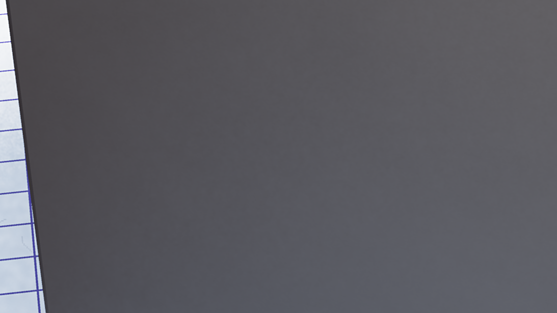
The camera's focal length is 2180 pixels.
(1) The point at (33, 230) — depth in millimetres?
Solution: Roughly 778 millimeters.
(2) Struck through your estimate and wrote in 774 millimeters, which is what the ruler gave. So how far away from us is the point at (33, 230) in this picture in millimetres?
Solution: 774 millimeters.
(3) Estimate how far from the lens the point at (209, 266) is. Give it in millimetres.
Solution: Roughly 629 millimeters.
